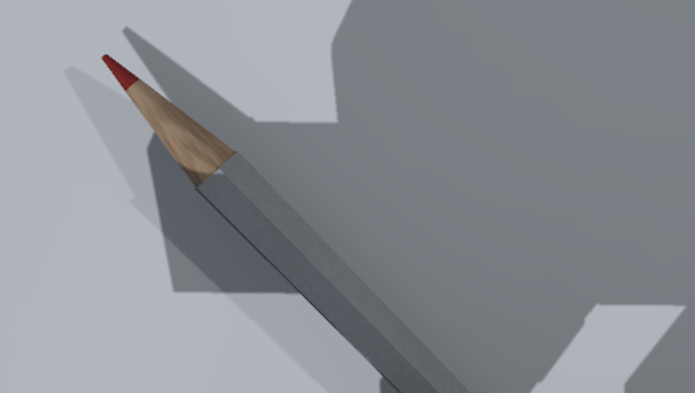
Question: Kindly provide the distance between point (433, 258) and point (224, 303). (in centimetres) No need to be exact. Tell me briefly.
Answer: About 3 cm, straight-line.

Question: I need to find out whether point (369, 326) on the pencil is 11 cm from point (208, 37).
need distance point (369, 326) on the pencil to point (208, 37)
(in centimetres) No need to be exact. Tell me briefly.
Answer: They're about 4 cm apart.

